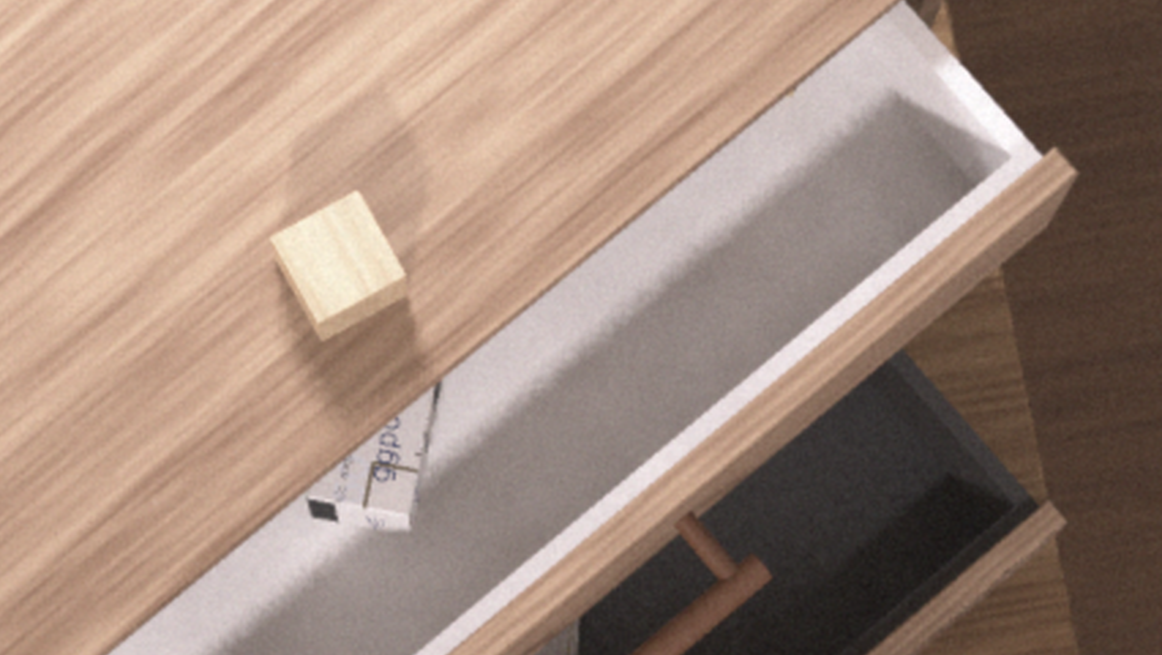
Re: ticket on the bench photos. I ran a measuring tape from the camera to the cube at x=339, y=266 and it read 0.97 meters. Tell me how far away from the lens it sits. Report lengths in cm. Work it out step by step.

Distance from the camera: about 97.0 cm (given)
Answer: 97.0 cm
